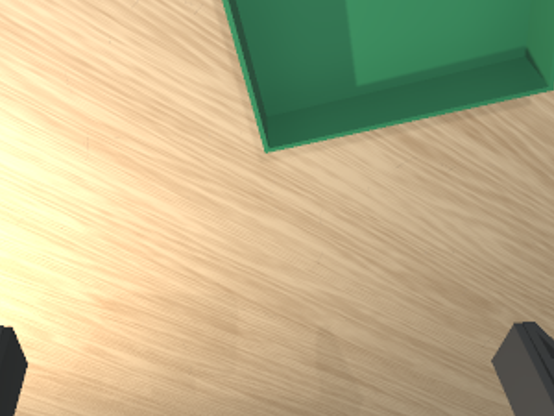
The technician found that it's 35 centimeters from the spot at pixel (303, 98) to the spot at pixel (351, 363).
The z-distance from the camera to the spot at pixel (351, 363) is 63 centimeters.
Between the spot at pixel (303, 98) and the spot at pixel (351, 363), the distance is 35 centimeters.
